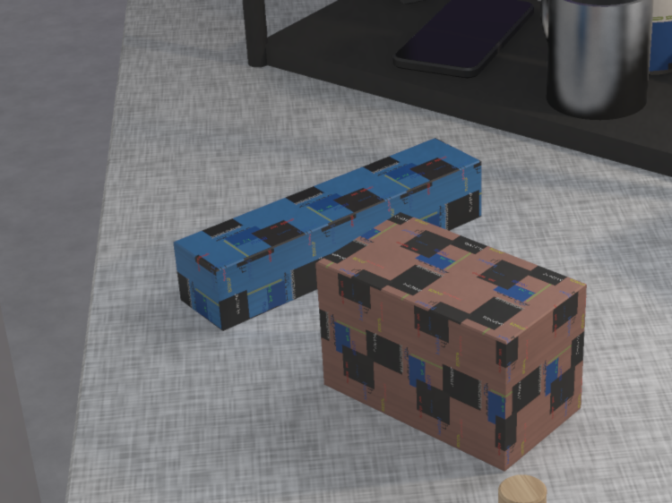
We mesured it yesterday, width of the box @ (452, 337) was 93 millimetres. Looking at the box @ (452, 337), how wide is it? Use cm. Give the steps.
True span ≈ 9.3 cm (given)
There's nothing to calculate: the width is 9.3 cm.
